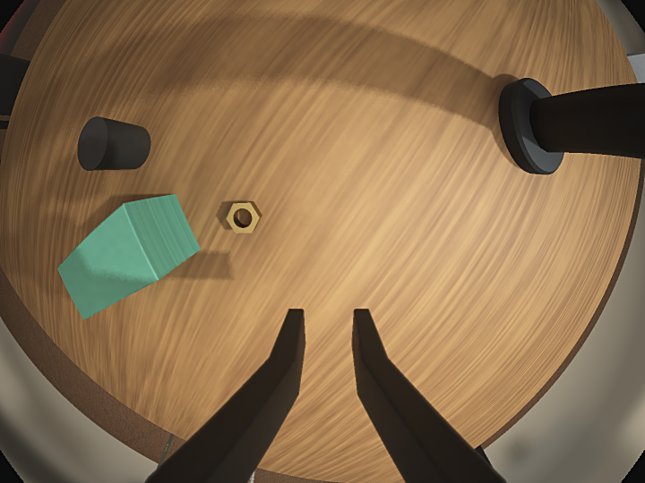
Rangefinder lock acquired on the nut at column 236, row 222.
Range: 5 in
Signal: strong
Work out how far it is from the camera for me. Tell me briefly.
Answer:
The nut at column 236, row 222 sits 5 in from the camera.
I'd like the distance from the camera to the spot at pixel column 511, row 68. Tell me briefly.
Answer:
The camera is separated from the spot at pixel column 511, row 68 by 4.3 in.
